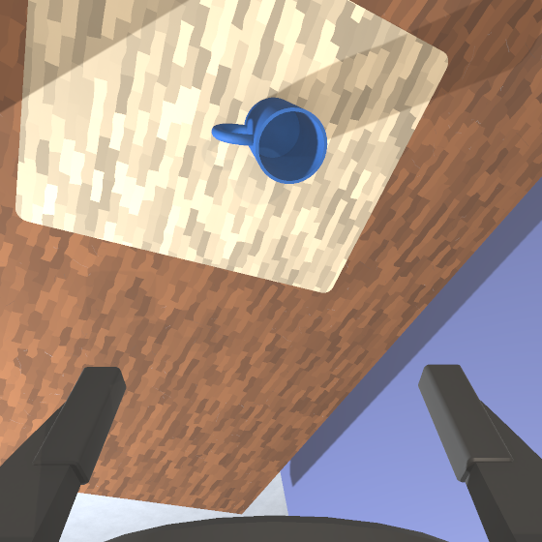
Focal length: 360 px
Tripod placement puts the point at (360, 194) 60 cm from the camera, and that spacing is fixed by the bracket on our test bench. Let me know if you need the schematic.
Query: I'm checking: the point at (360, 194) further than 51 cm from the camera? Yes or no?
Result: Yes.
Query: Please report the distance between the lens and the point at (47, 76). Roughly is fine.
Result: The z-distance from the camera to the point at (47, 76) is 45 cm.
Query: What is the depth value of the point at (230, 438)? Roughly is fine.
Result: The depth of the point at (230, 438) is 86 cm.
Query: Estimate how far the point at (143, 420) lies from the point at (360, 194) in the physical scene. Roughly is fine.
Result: A string stretched from the point at (360, 194) to the point at (143, 420) would measure 65 cm.
